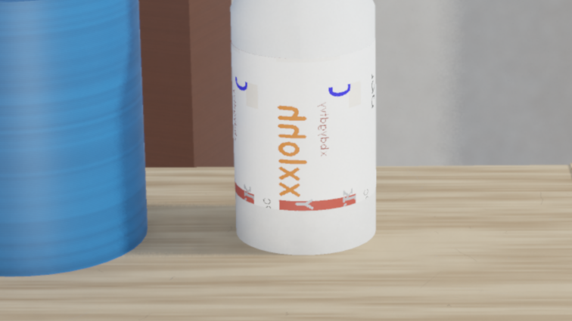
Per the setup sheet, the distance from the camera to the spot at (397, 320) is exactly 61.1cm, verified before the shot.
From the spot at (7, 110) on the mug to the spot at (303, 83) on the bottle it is 9.2cm.
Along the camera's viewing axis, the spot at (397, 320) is 61.1cm out.
